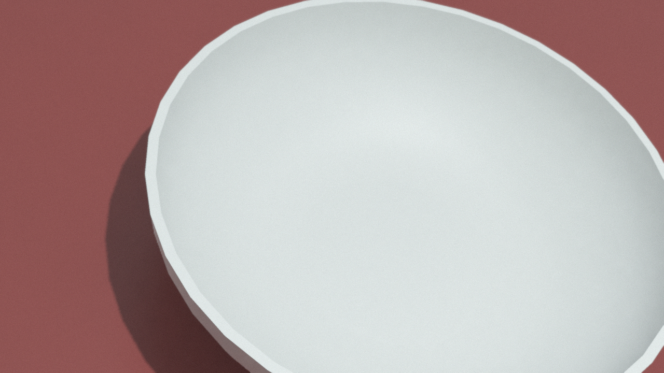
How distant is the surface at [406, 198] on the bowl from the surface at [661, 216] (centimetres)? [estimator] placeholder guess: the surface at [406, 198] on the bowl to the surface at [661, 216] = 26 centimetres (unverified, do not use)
8.5 centimetres
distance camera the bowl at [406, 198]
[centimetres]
36.7 centimetres
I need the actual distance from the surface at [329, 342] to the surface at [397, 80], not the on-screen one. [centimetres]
10.6 centimetres
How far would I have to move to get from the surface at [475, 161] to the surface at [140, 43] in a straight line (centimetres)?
13.2 centimetres
